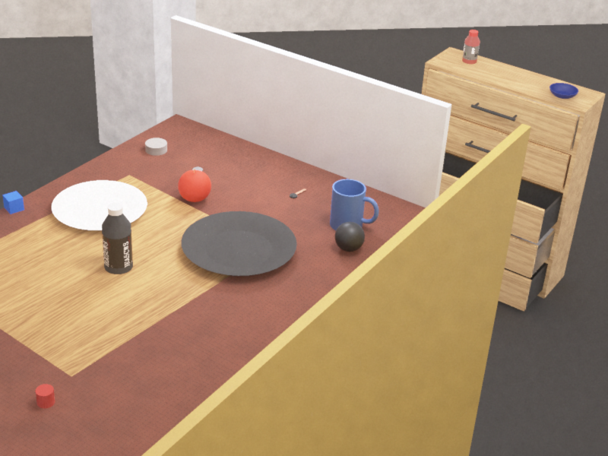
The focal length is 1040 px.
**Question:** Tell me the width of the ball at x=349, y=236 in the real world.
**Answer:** about 0.06 meters

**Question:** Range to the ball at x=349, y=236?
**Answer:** about 2.19 meters

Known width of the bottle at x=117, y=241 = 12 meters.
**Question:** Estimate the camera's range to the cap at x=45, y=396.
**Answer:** about 1.78 meters

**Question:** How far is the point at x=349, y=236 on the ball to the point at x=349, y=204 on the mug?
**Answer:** about 0.09 meters

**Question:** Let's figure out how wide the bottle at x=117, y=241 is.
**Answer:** Roughly 0.06 meters. The 12 meters figure must have the wrong number or unit.

